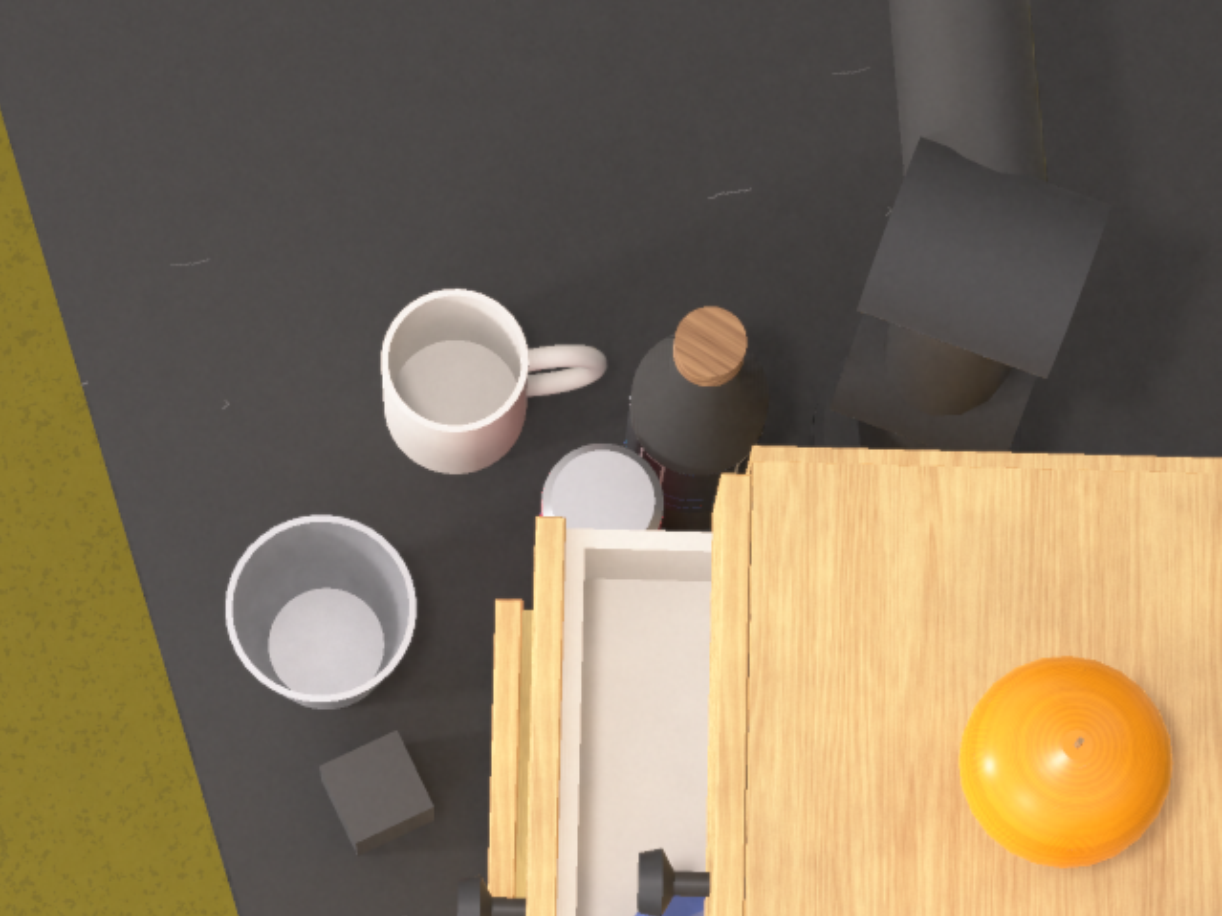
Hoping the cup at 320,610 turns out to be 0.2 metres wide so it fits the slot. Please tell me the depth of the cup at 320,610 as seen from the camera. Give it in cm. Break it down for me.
Real size ~ 8.4 cm
Edges: (254, 675), (386, 542)
Size in the image = sqrt((386 - 254)**2 + (675 - 542)**2) = 187 px
Focal length ~ 4890 px
Distance = focal length * real size / size in the image = 4890 * 8.4 / 187 = 219.7 cm
